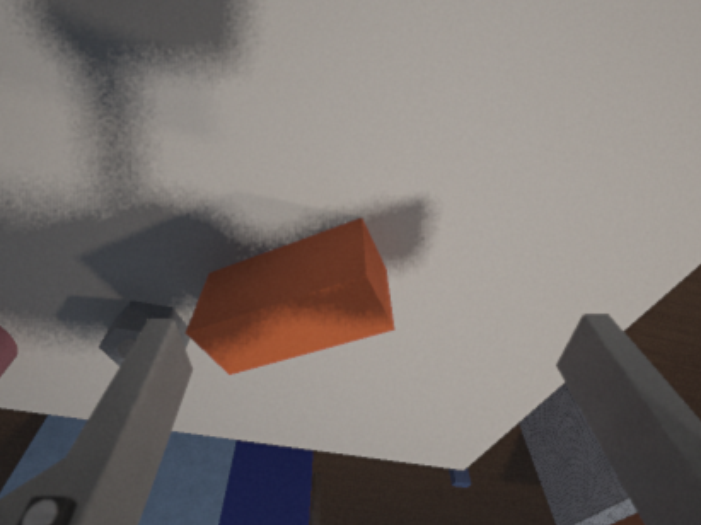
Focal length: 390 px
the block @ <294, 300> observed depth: 157 millimeters
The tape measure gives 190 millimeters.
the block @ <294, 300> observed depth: 190 millimeters
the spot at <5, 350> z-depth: 273 millimeters
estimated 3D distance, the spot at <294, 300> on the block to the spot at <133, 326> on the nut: 124 millimeters
